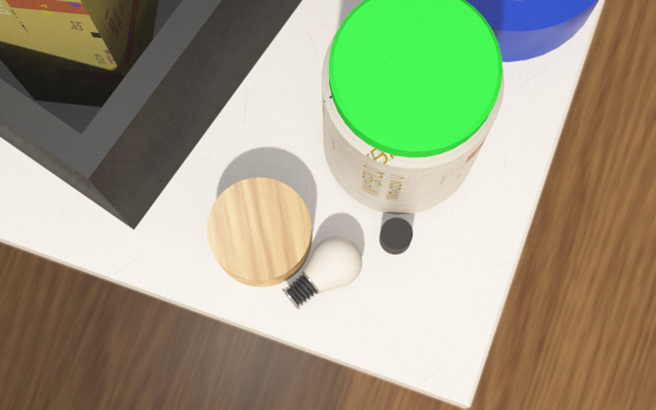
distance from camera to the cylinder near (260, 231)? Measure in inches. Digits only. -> 23.5
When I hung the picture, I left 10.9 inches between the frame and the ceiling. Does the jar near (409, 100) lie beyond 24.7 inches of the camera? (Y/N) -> N.
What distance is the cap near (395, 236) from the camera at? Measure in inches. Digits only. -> 23.8
